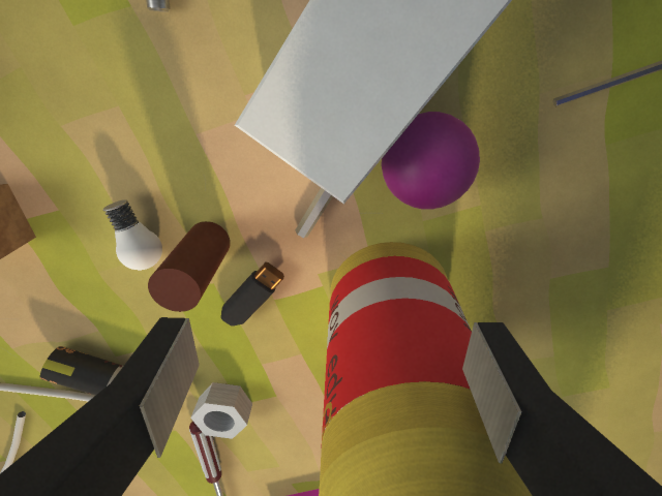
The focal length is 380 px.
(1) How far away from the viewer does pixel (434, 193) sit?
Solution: 14.6 cm
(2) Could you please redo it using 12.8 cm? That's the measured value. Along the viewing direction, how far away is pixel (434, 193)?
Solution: 12.8 cm
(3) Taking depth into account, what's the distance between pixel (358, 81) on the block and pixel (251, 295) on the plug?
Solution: 11.5 cm
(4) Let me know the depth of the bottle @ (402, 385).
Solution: 10.2 cm
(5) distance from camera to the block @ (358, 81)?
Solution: 9.6 cm
